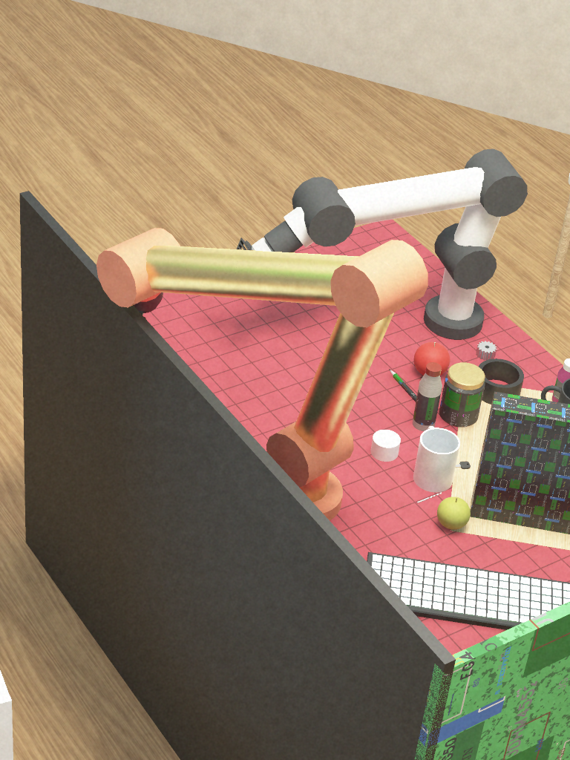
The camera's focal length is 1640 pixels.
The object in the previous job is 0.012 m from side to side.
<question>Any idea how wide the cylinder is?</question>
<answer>0.05 m.</answer>
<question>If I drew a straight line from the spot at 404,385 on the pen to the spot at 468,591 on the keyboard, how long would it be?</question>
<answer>0.59 m.</answer>
